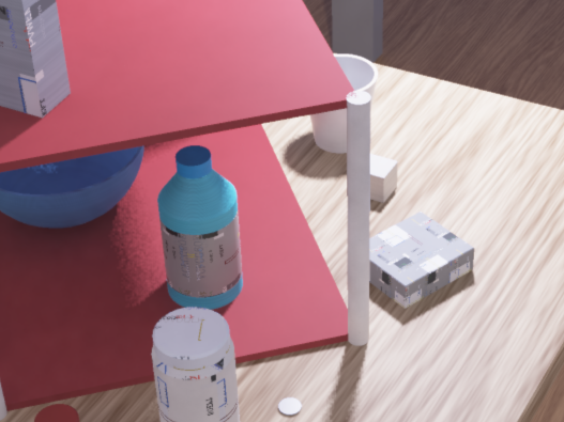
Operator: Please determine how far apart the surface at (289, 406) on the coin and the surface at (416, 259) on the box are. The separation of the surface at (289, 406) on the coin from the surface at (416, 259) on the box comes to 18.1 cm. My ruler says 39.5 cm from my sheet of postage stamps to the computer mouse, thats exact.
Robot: 18.1 cm
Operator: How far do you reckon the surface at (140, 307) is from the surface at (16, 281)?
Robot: 11.7 cm
